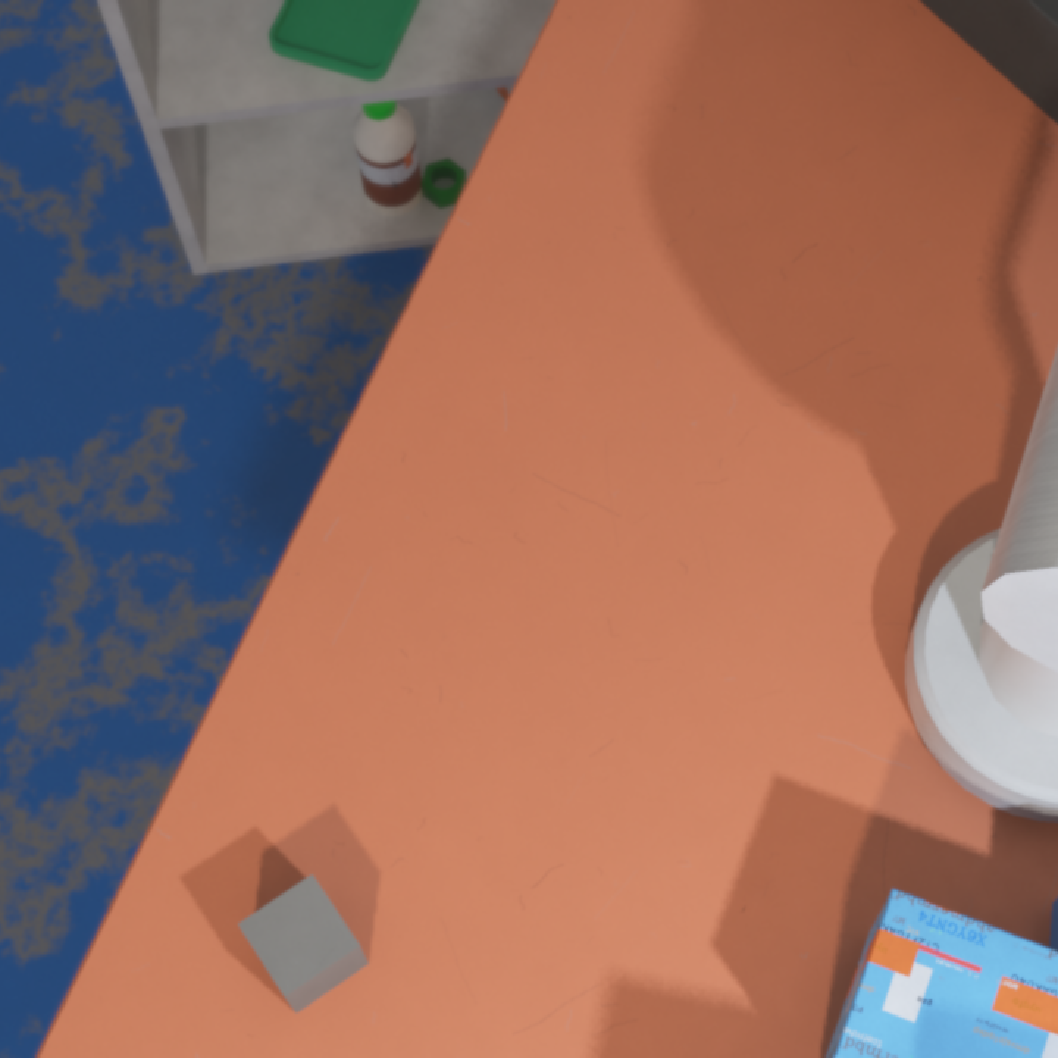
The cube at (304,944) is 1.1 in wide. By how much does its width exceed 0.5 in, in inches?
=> 0.6
